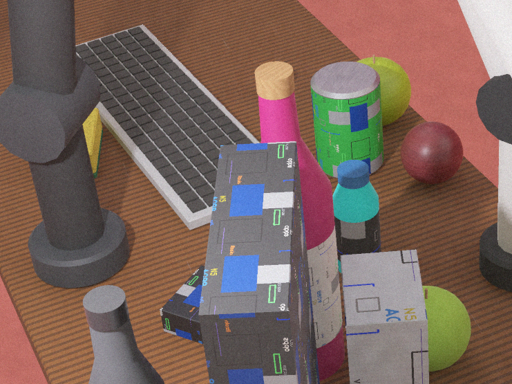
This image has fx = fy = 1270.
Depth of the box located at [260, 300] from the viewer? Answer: It's 79.5 cm away.
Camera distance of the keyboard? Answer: It's 148.2 cm away.
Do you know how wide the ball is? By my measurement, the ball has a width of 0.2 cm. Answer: That 0.2 cm doesn't fit this picture. I'd estimate 6.4 cm.
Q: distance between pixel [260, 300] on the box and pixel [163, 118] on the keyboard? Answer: 72.1 cm or so.
